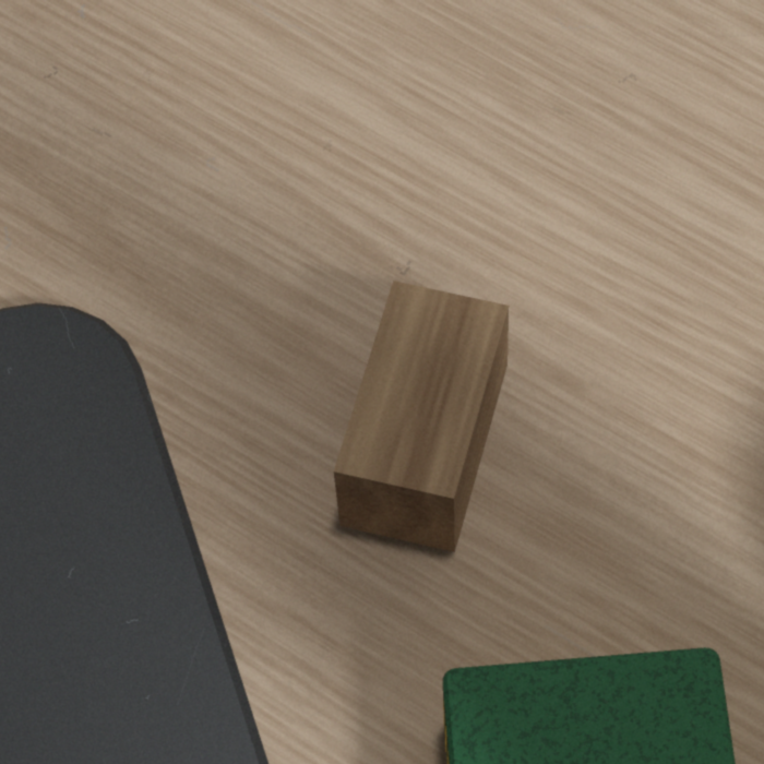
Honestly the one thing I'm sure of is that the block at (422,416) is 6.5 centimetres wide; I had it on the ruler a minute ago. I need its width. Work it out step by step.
Physical size: about 6.5 cm (as stated)
So the width is 6.5 cm.
